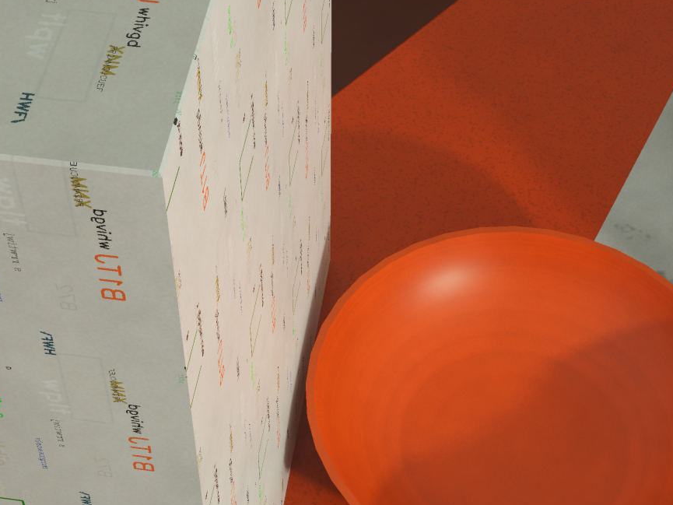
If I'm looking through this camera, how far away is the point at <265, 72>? 38.3 centimeters
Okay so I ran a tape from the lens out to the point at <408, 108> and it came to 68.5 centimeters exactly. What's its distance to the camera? 68.5 centimeters
